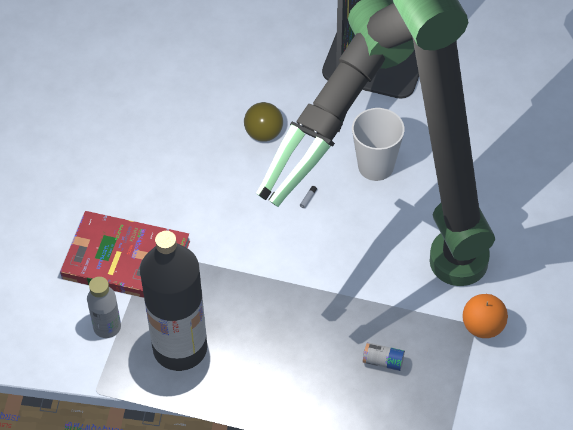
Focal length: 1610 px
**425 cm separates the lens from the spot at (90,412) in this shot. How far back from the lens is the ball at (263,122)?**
363 cm

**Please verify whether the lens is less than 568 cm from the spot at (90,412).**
yes

